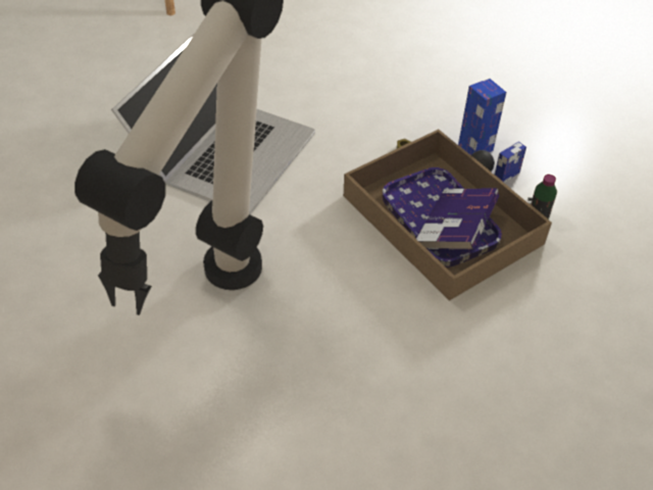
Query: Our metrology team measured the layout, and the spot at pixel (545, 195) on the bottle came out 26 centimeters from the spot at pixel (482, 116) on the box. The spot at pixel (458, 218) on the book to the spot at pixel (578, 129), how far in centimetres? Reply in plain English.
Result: It comes to 55 centimeters.
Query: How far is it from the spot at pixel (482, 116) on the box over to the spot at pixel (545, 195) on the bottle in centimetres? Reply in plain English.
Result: You said it's 26 centimeters.
